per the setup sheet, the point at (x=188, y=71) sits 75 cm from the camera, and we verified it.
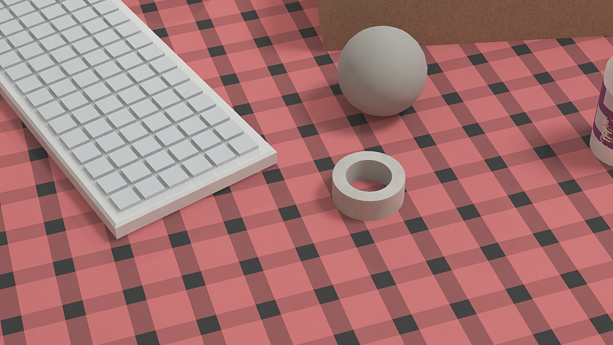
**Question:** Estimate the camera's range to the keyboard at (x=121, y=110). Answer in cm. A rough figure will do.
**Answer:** 72

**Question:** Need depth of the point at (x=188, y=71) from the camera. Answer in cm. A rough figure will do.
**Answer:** 75

